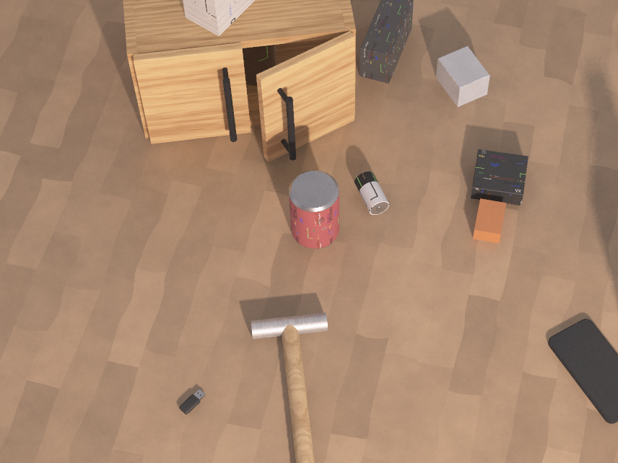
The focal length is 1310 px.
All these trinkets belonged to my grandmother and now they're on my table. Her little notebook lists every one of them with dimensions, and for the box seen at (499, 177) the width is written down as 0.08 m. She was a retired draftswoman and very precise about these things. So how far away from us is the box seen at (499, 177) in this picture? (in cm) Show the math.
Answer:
True size: about 8.0 cm (as stated)
Opposite edges: (474, 173), (524, 180)
Size in the image = sqrt((524 - 474)^2 + (180 - 173)^2) = 50 px
Distance from the camera = focal length * true size / size in the image = 1310 * 8.0 / 50 = 209.6 cm
